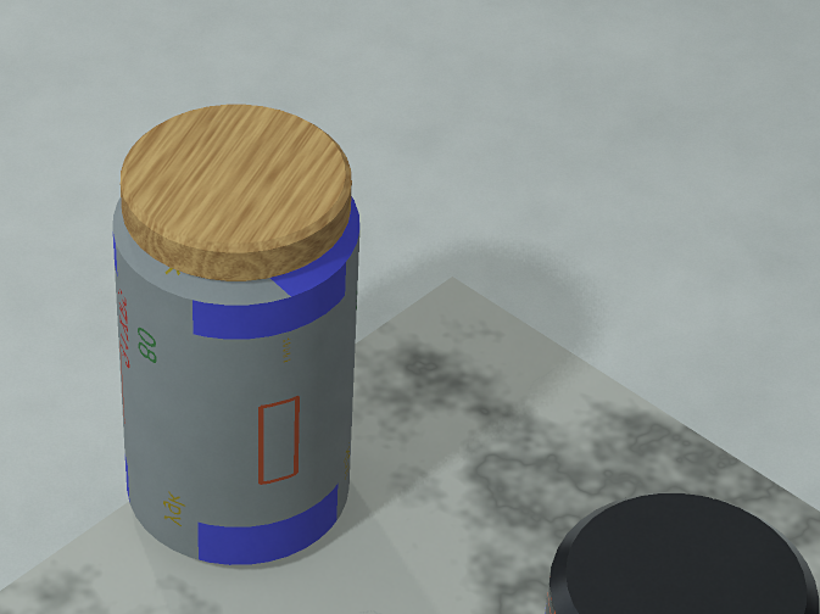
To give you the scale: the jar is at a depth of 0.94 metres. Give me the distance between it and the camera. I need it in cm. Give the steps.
Distance ≈ 94.0 cm (given)
So the depth is 94.0 cm.
